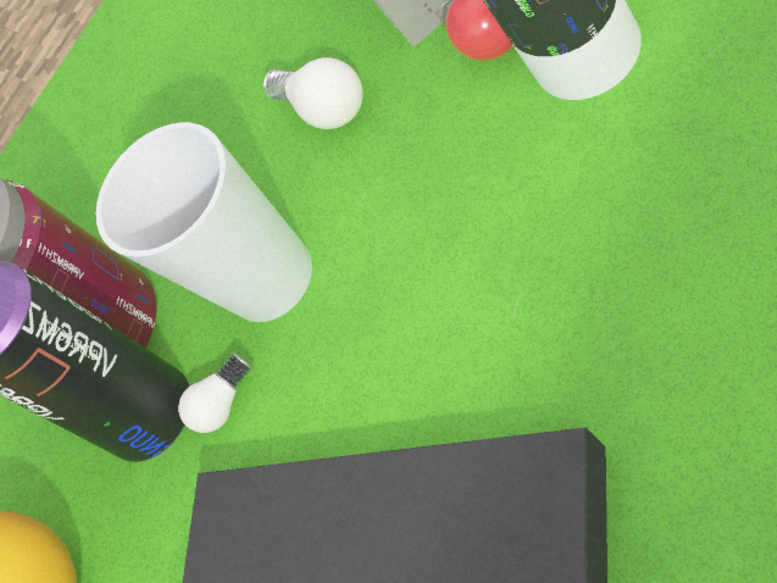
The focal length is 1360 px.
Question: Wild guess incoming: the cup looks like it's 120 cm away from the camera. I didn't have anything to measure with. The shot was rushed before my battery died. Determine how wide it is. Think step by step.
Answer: Distance from the camera ~ 64.3 cm
Opposite edges: (179, 284), (240, 168)
Size in pixels = sqrt((240 - 179)**2 + (284 - 168)**2) = 131 px
Real size = distance from the camera * size in pixels / focal length = 64.3 * 131 / 1360 = 6.2 cm
